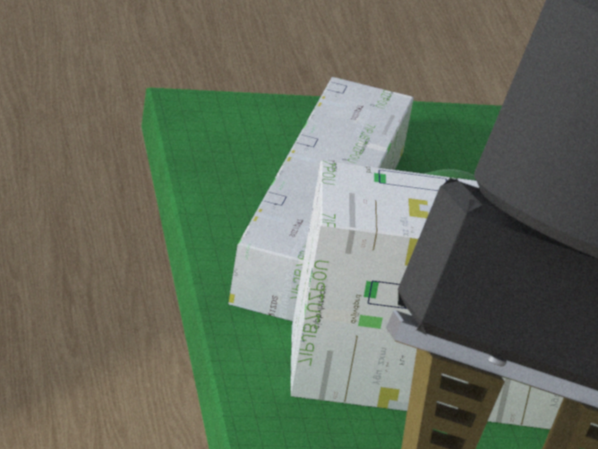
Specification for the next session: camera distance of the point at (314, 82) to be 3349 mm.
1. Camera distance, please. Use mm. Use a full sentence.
The point at (314, 82) is at a depth of 3083 mm.
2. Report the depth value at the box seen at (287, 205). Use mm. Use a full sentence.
The depth of the box seen at (287, 205) is 1304 mm.
